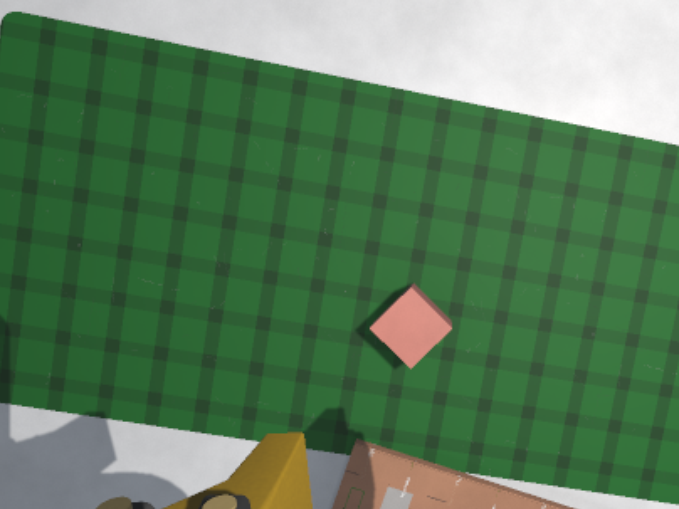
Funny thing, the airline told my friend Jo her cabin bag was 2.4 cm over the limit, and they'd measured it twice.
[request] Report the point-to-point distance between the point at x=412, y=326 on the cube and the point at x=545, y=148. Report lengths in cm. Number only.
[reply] 16
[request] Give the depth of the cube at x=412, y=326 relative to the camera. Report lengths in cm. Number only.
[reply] 40
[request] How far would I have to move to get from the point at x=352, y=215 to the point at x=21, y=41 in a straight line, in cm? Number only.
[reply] 25
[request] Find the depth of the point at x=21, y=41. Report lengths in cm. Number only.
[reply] 48
